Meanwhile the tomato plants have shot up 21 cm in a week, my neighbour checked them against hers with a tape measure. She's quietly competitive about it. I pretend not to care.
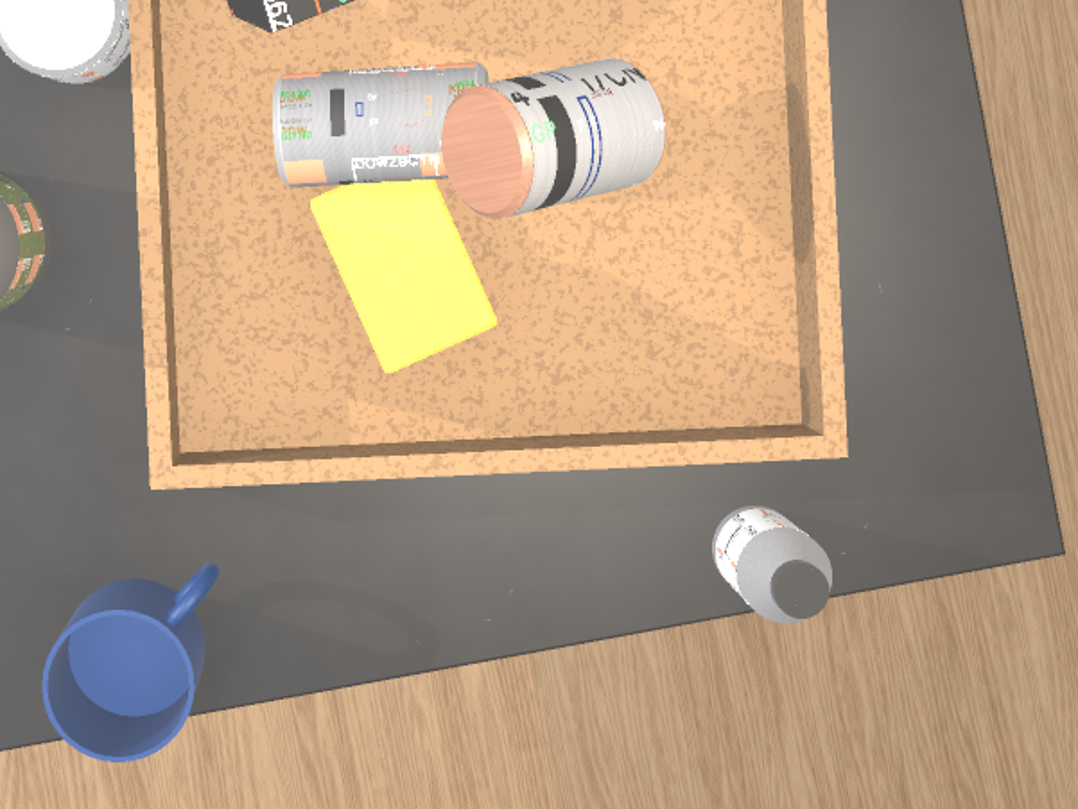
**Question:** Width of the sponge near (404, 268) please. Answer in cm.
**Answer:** The sponge near (404, 268): about 7 cm.

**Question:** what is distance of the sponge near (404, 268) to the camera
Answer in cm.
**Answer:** The camera is 152 cm from the sponge near (404, 268).

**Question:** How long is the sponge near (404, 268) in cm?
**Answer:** About 11 cm.

